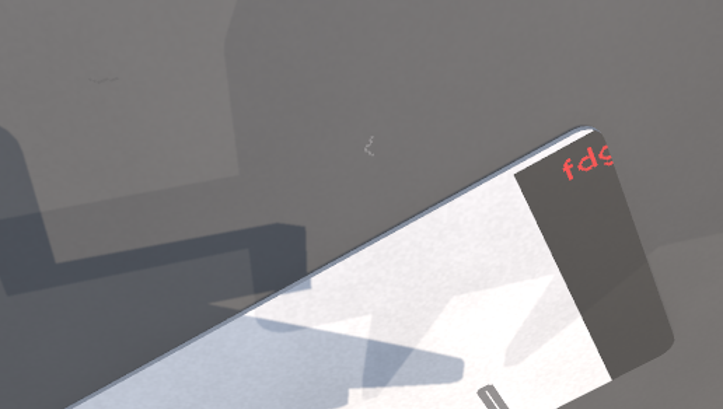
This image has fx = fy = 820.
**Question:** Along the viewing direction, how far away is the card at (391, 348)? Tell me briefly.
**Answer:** Roughly 120 millimeters from the viewpoint.

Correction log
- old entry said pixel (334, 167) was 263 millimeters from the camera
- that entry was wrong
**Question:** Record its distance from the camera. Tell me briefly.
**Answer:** The camera is 99 millimeters from pixel (334, 167).

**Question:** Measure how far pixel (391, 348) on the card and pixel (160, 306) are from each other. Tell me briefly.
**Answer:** 34 millimeters or so.

